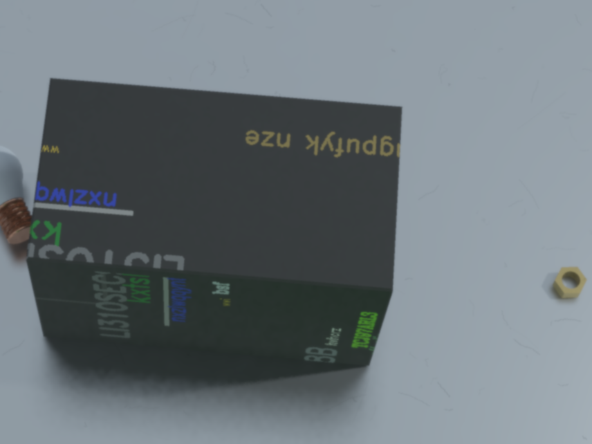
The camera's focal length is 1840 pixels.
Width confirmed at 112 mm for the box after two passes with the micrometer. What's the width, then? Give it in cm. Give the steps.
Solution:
True span = 11.2 cm, as given
Answer: 11.2 cm
